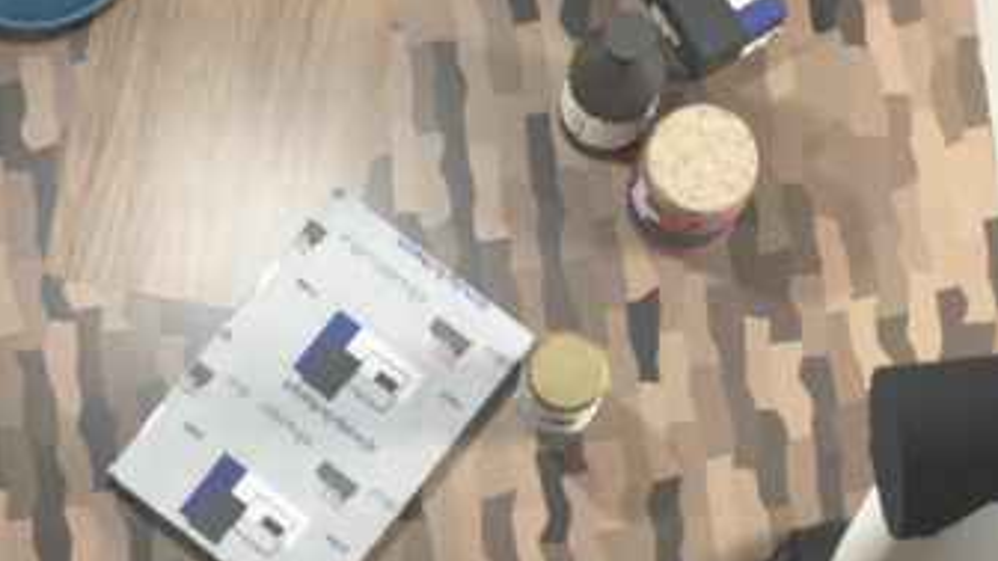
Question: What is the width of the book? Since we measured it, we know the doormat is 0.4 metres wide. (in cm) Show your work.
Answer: Depth ≈ 211.7 cm
Edge pixels: (223, 328), (419, 482)
Apparent size = √((419 − 223)² + (482 − 328)²) = 249 px
Focal length ≈ 3230 px
True size = depth × apparent size / focal length = 211.7 × 249 / 3230 = 16.3 cm
